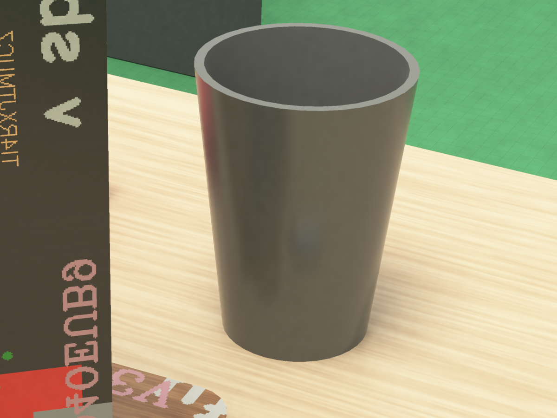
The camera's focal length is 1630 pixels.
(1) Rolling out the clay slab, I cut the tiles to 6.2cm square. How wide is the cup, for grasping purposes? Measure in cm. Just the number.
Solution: 5.8
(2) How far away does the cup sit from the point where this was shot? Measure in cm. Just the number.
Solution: 47.3
